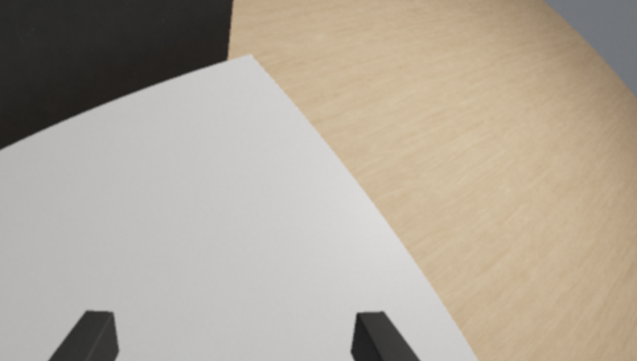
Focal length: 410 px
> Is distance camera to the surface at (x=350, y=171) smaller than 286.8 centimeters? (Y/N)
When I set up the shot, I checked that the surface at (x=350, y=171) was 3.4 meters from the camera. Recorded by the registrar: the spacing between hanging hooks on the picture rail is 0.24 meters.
N
